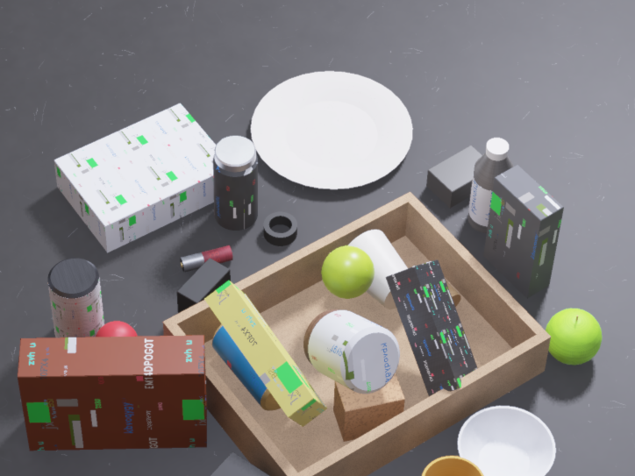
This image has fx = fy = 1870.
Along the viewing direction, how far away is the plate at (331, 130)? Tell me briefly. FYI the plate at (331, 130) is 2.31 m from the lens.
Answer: 2.31 m, going by the figure you gave.
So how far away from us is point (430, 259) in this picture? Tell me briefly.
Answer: The camera is 2.18 m from point (430, 259).
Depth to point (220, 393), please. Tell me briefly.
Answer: It's 1.98 m away.
